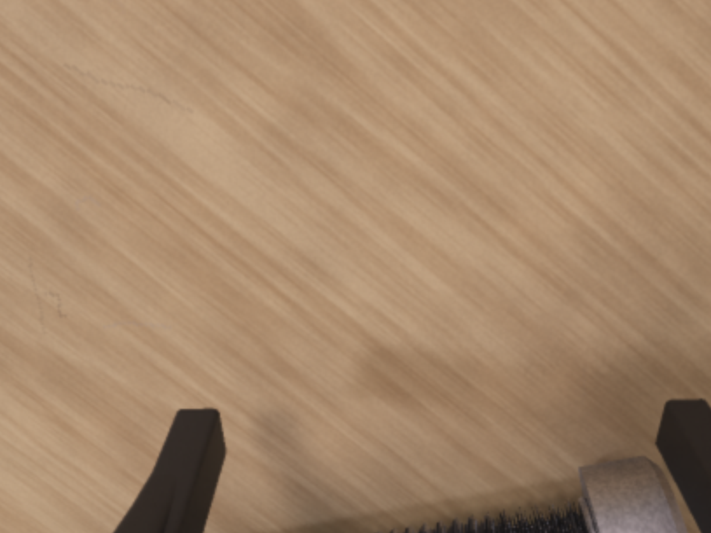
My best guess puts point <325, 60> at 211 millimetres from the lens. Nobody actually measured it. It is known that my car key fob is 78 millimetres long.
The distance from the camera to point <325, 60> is 125 millimetres.
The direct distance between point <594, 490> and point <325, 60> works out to 98 millimetres.
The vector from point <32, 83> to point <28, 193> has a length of 23 millimetres.
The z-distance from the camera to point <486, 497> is 147 millimetres.
